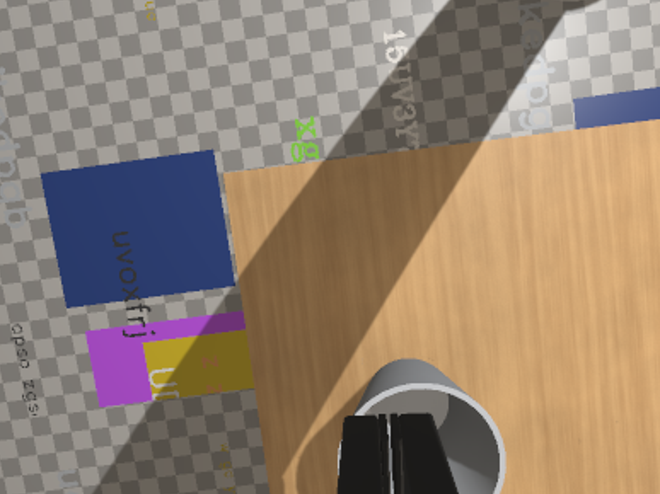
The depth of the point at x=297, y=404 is 33.5 centimetres.
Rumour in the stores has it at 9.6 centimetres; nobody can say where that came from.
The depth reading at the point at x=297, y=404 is 33.5 centimetres.
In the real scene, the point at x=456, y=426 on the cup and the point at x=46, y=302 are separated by 28.3 centimetres, point to point.
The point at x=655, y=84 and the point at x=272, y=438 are 34.1 centimetres apart.
